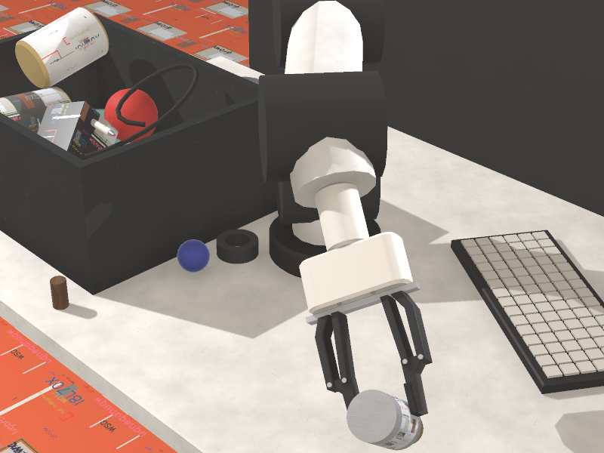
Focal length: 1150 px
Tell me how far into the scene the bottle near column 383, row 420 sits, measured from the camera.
roughly 984mm
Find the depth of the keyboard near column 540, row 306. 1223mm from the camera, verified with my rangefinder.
1223mm
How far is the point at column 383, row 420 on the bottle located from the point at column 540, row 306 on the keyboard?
roughly 373mm
